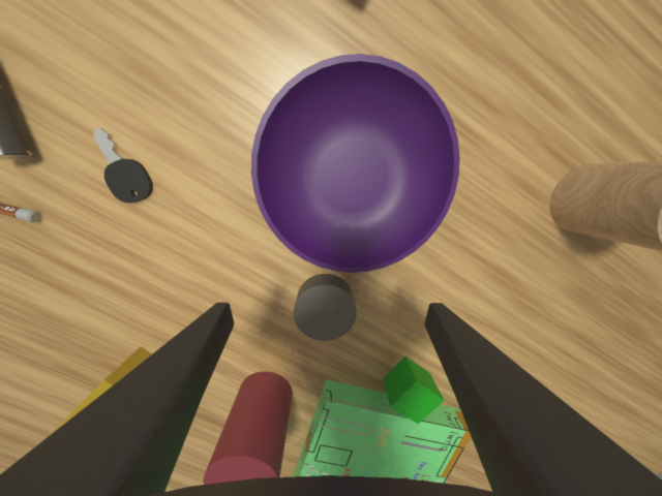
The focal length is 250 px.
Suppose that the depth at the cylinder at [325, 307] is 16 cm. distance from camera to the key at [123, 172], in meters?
0.153
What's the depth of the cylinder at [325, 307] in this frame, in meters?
0.16
